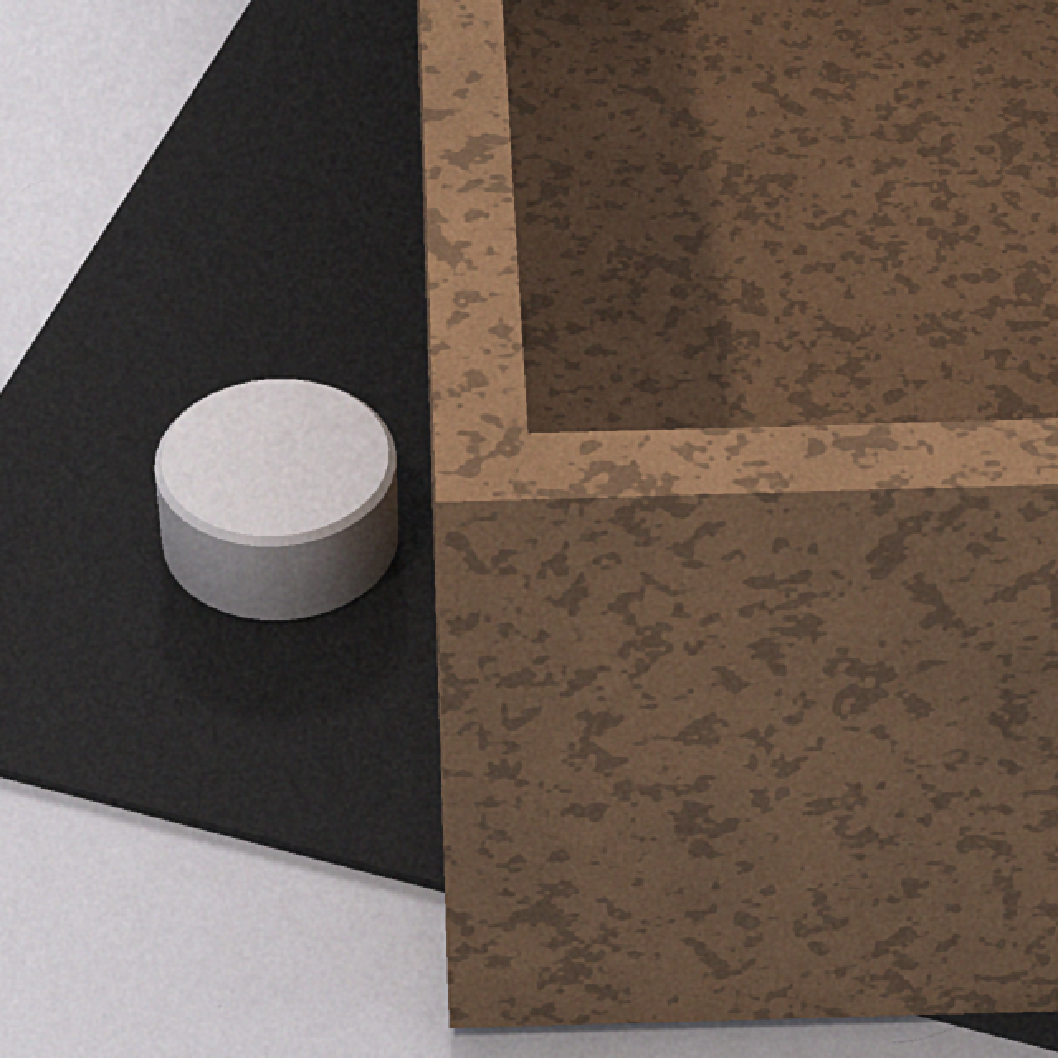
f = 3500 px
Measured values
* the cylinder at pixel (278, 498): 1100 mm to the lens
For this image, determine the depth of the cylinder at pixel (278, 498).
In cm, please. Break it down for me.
Distance = 110.0 cm (as stated)
Answer: 110.0 cm
